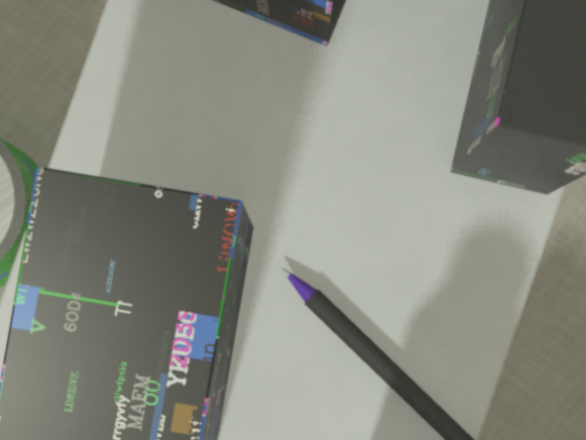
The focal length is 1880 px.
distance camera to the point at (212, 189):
750 mm
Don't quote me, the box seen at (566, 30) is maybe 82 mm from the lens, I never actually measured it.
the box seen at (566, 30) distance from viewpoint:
578 mm
